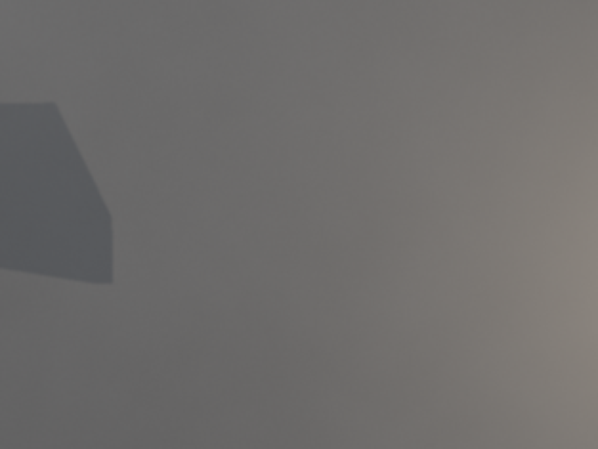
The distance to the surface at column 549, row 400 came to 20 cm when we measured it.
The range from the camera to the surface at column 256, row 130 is 18 cm.
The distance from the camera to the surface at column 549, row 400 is 20 cm.
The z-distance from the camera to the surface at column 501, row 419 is 20 cm.
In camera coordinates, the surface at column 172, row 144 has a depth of 18 cm.
